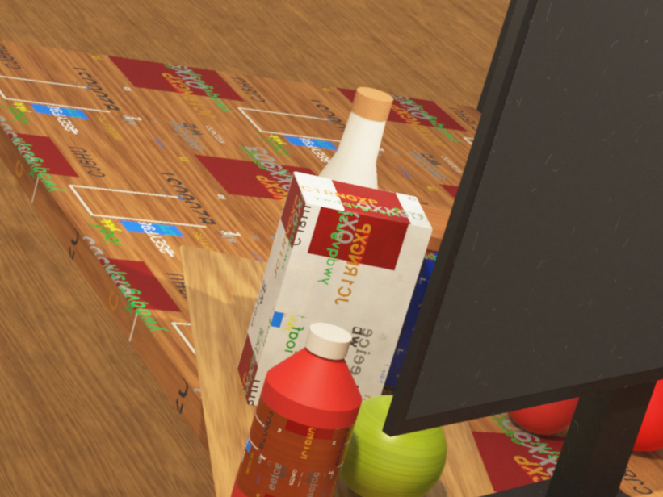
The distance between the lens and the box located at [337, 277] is 1.78 m.
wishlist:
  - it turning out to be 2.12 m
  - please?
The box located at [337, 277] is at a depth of 1.78 m.
